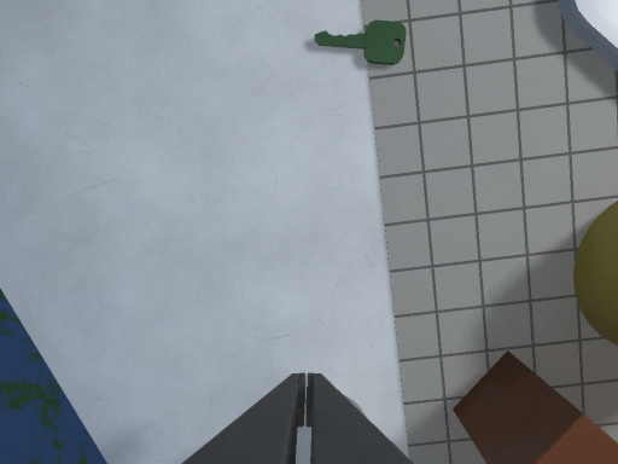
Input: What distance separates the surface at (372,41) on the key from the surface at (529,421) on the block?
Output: roughly 196 mm
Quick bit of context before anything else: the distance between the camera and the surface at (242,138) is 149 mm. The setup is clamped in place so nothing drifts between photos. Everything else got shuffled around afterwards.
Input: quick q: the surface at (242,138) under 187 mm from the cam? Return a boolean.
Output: true
